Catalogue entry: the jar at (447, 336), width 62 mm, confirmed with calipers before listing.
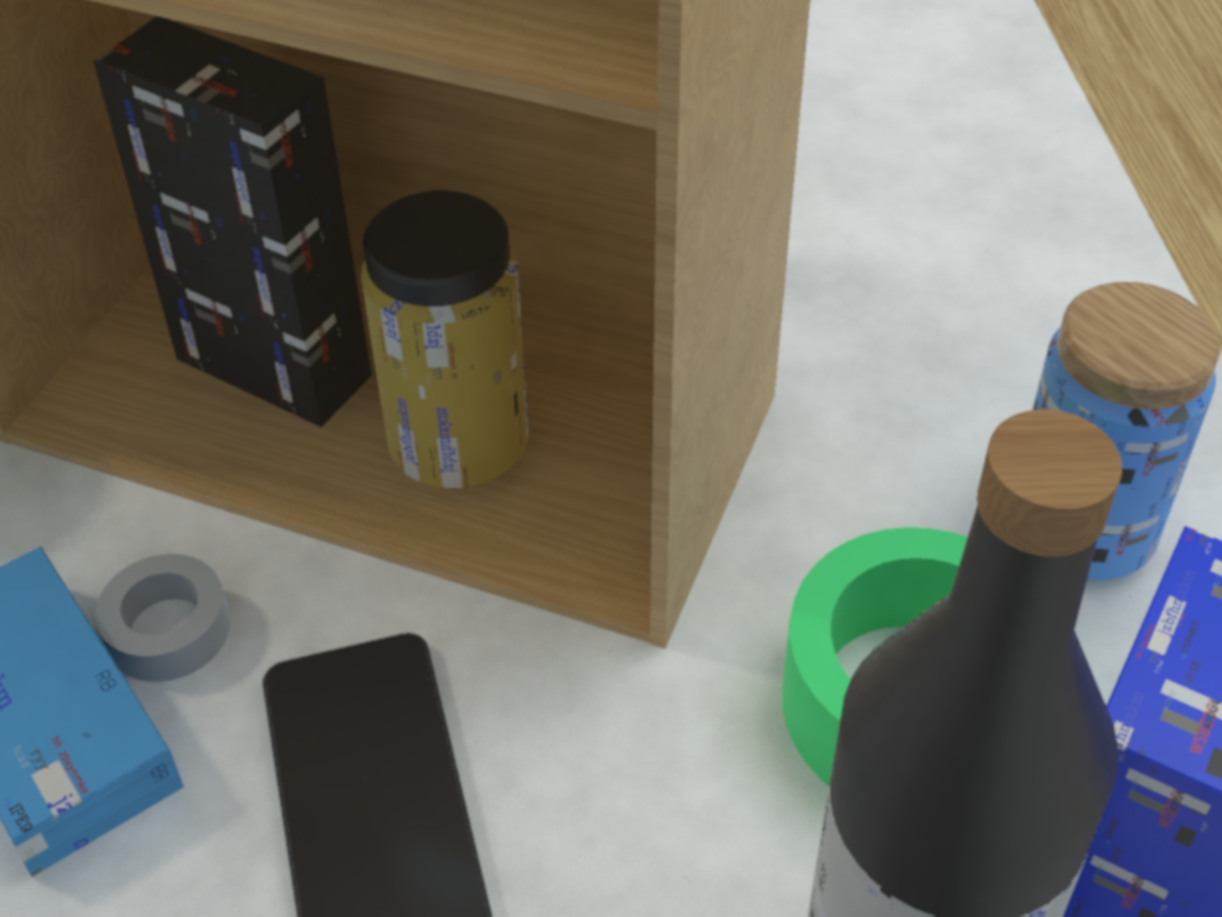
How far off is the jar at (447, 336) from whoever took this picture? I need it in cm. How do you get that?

Real size: about 6.2 cm (your figure)
Edges: (372, 350), (521, 327)
Apparent size = sqrt((521 - 372)^2 + (350 - 327)^2) = 151 px
Focal length: about 1640 px
Depth = focal length * real size / apparent size = 1640 * 6.2 / 151 = 67.3 cm
